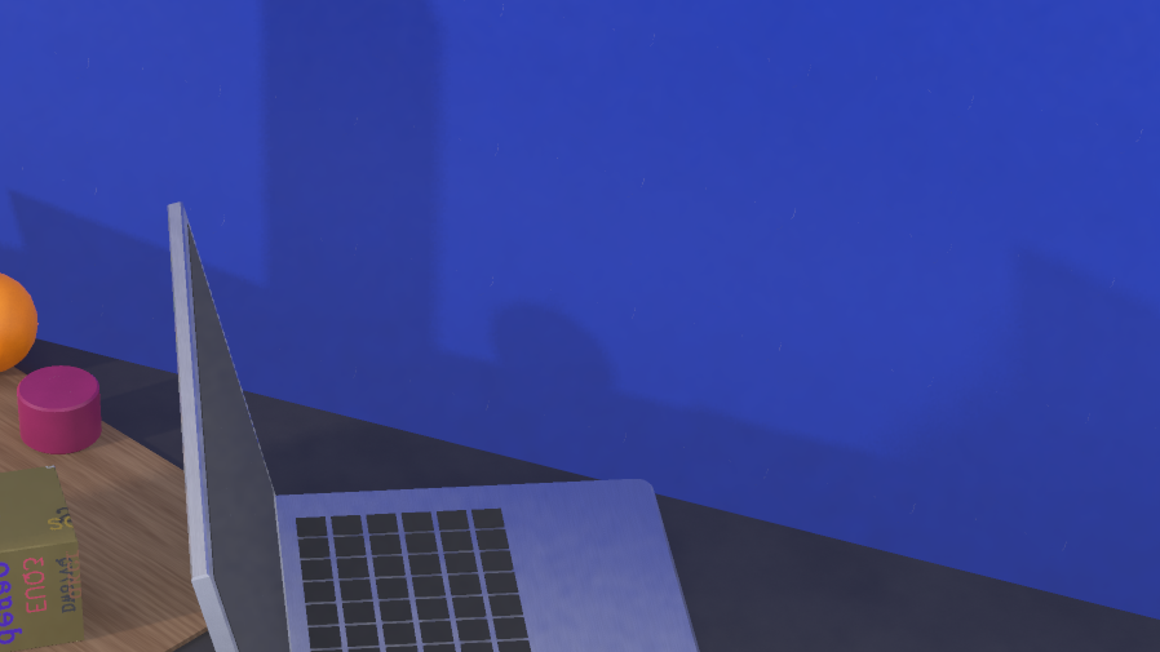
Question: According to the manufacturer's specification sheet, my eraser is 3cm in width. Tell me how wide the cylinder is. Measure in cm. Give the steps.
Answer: Distance ≈ 162.4 cm
Endpoints: (18, 413), (99, 406)
Apparent size = sqrt((99 - 18)^2 + (413 - 406)^2) = 81 px
Focal length ≈ 2920 px
Actual size = distance * apparent size / focal length = 162.4 * 81 / 2920 = 4.5 cm
